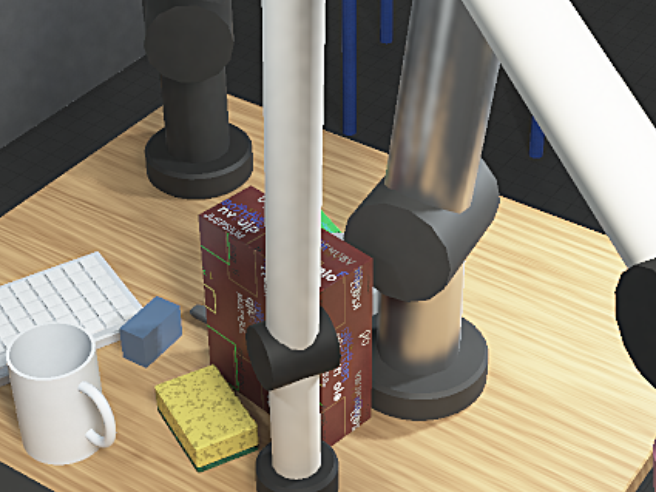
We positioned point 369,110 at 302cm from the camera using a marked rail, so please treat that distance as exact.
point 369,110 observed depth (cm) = 302
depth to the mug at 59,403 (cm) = 127
